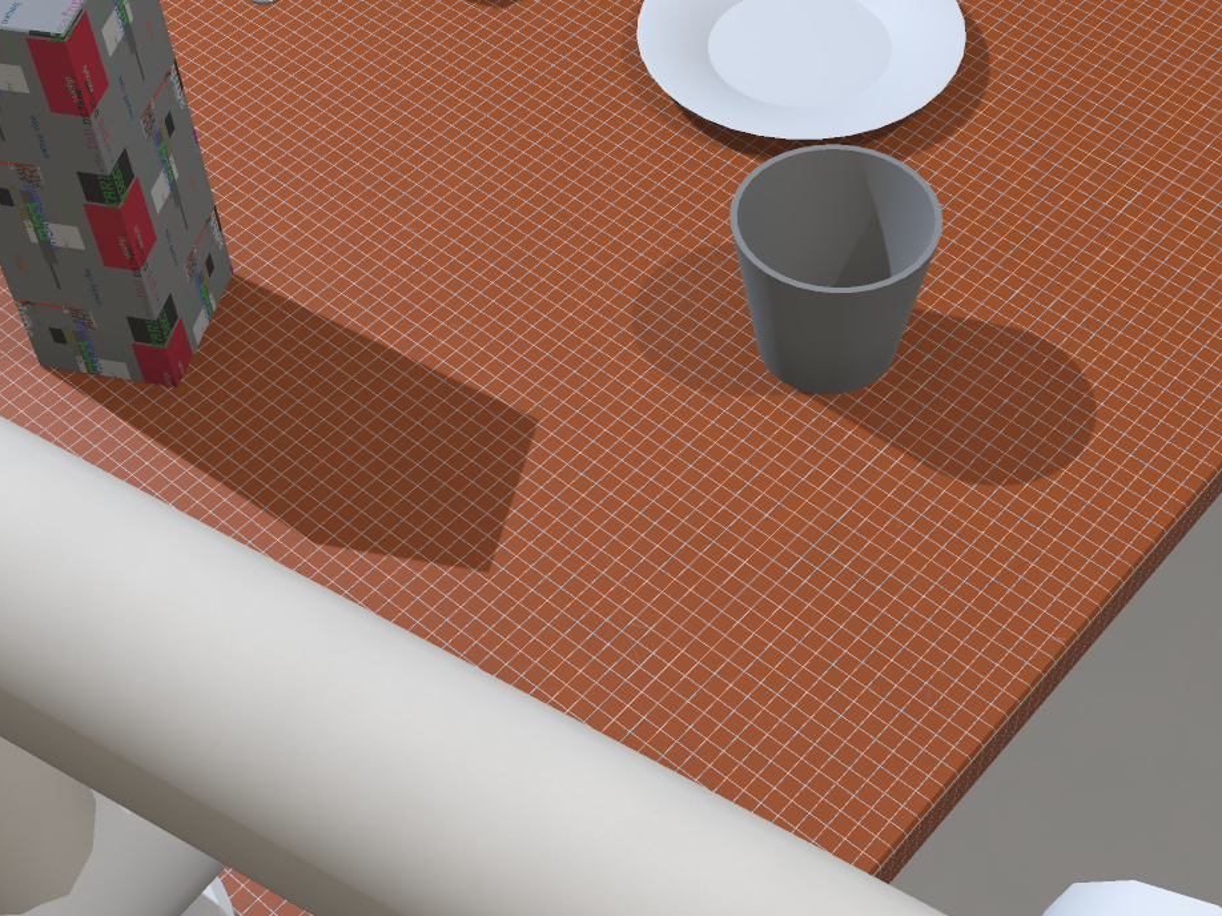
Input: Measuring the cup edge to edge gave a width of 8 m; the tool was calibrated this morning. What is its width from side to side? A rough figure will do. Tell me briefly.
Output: 8 m can't be right. It looks like about 8 cm.
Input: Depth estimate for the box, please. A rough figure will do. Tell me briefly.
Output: Approximately 77 cm.
